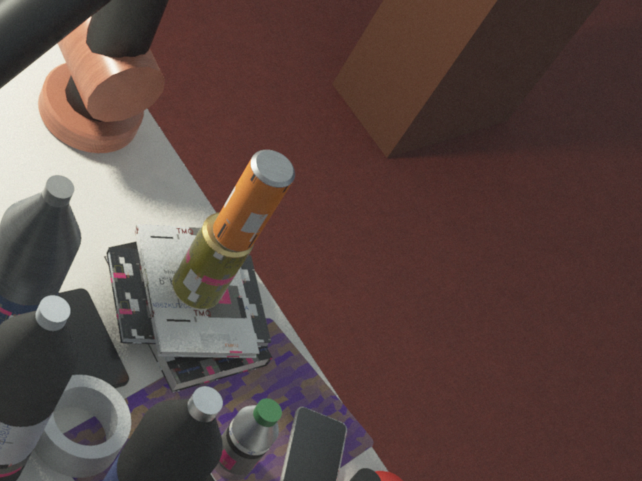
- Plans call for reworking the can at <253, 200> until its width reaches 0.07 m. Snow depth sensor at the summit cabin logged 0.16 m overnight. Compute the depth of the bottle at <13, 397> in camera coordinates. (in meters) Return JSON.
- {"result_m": 1.36}
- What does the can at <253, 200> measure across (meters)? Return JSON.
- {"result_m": 0.05}
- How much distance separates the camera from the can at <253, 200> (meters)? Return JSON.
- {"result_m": 1.54}
